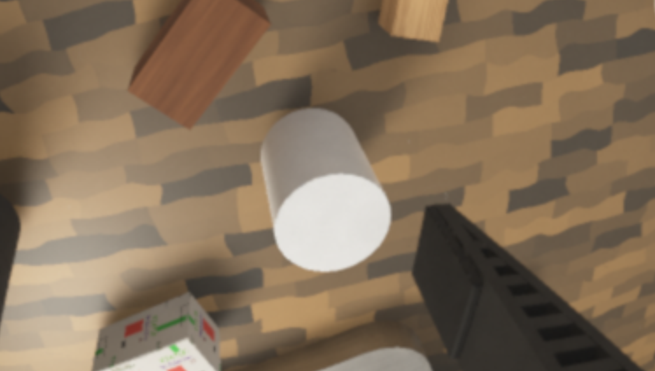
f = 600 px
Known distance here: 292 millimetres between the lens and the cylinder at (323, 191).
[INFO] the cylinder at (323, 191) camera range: 292 millimetres
